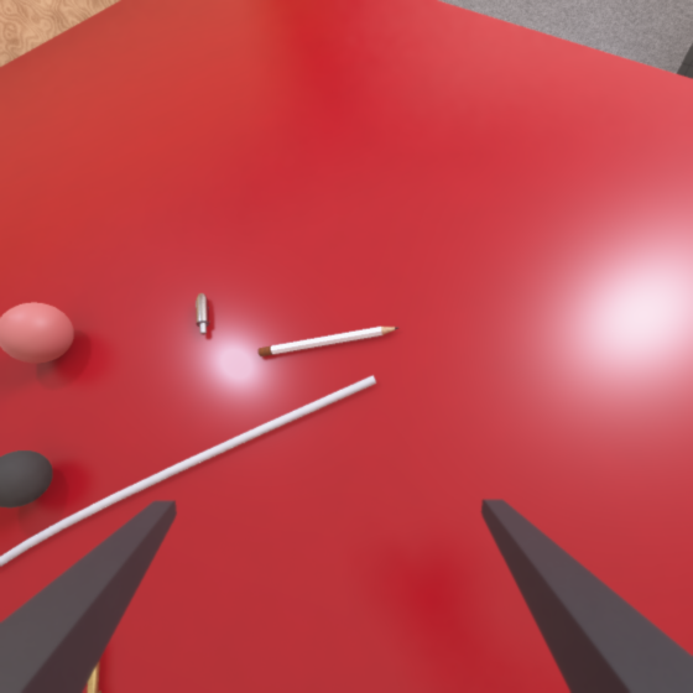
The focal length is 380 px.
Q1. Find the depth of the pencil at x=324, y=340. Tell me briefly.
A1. Roughly 320 mm.

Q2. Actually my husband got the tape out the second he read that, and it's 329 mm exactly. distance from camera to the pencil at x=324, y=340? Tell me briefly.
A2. You said it's 329 mm.

